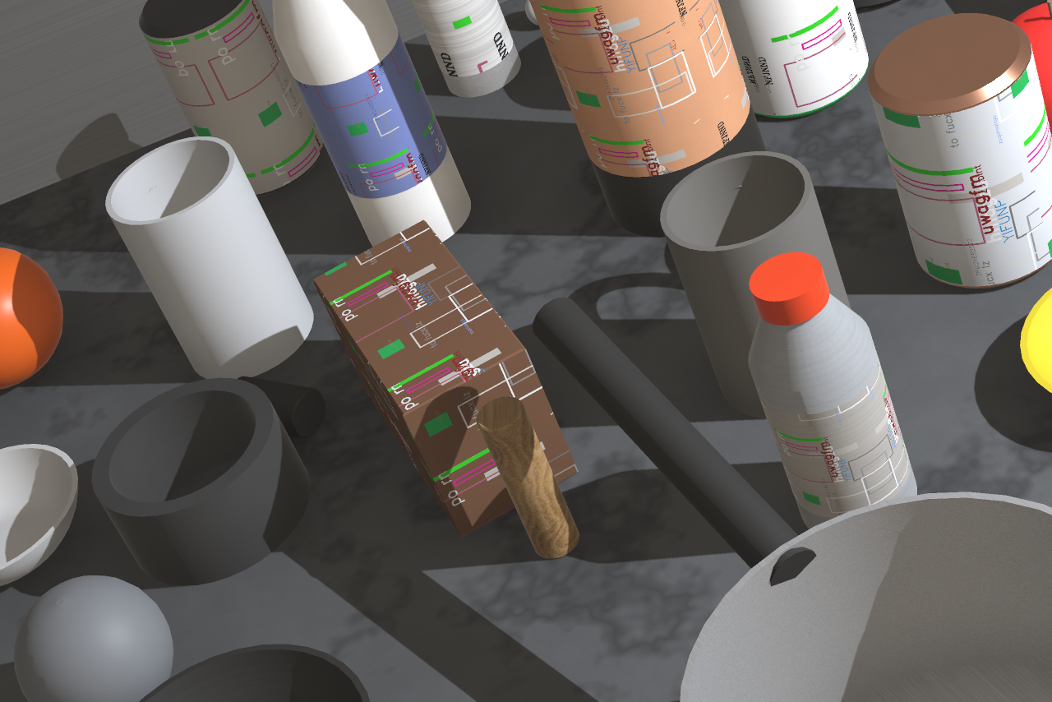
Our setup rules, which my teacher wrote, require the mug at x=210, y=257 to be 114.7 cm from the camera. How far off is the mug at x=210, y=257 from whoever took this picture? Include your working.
Actual size ≈ 12.9 cm
Endpoints: (153, 149), (272, 366)
Apparent size = √((272 − 153)² + (366 − 149)²) = 247 px
Focal length ≈ 2340 px
Distance from the camera = focal length × actual size / apparent size = 2340 × 12.9 / 247 = 122.2 cm
